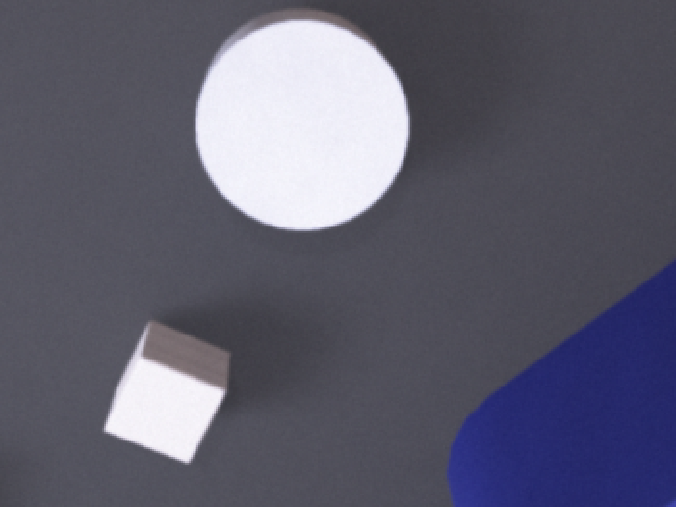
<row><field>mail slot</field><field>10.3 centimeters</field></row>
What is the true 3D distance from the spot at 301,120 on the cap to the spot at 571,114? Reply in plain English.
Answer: Looks like 7.5 centimeters.
